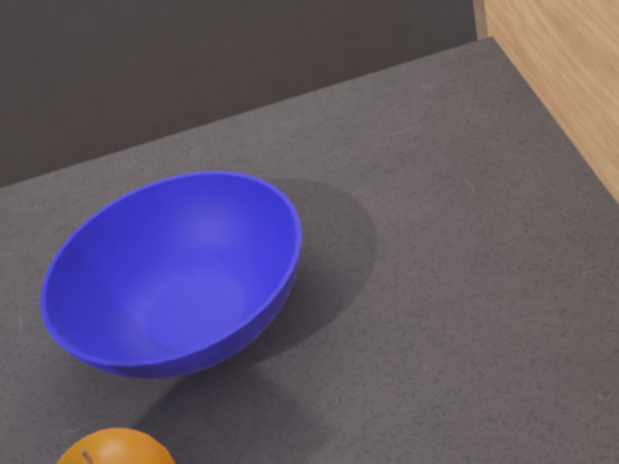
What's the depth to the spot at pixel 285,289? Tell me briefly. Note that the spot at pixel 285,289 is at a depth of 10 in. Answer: Based on your figure, 10 in.
